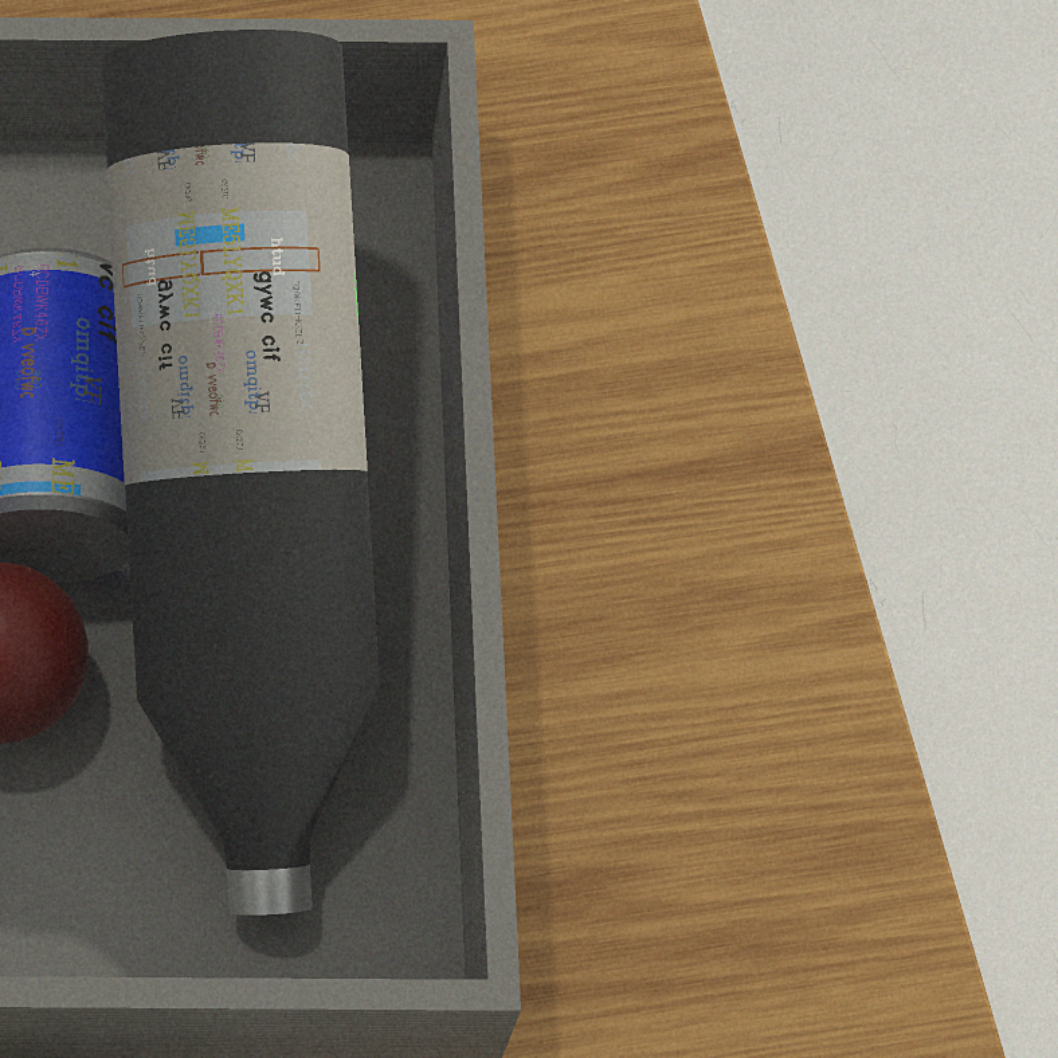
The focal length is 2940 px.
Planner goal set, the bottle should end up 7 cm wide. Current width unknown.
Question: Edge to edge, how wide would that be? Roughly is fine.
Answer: I'd estimate 9 cm.

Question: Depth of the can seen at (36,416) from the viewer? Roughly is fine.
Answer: I'd estimate 108 cm.

